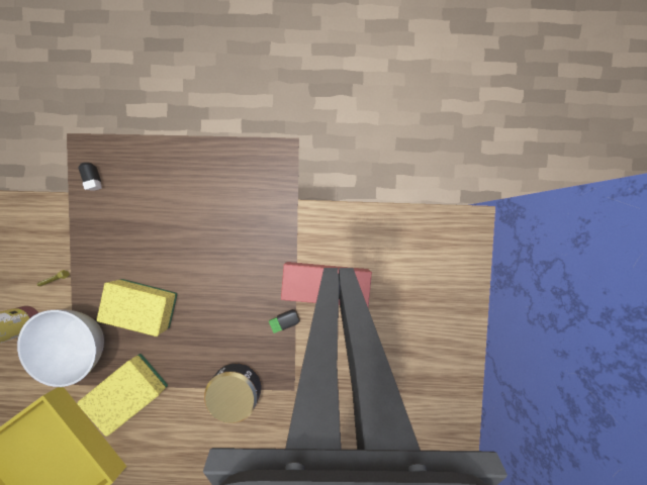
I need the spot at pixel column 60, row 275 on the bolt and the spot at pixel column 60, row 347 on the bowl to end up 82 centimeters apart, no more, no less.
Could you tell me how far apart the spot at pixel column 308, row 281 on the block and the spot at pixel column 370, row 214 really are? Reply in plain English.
From the spot at pixel column 308, row 281 on the block to the spot at pixel column 370, row 214 it is 15 centimeters.
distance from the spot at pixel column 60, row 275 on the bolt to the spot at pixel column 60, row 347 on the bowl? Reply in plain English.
Between the spot at pixel column 60, row 275 on the bolt and the spot at pixel column 60, row 347 on the bowl, the distance is 12 centimeters.
